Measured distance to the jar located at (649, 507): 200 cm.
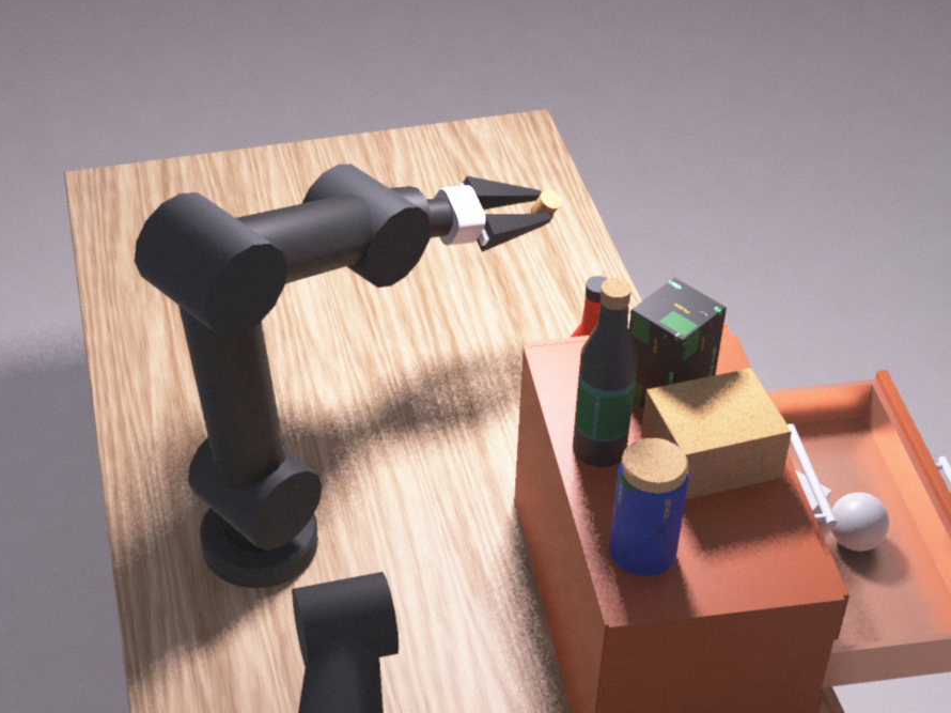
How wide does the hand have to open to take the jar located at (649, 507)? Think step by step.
Distance from the camera = 200.0 cm (your figure)
Endpoints: (614, 502), (683, 512)
Apparent size = √((683 - 614)² + (512 - 502)²) = 70 px
Focal length ≈ 1730 px
Real size = distance from the camera × apparent size / focal length = 200.0 × 70 / 1730 = 8.1 cm
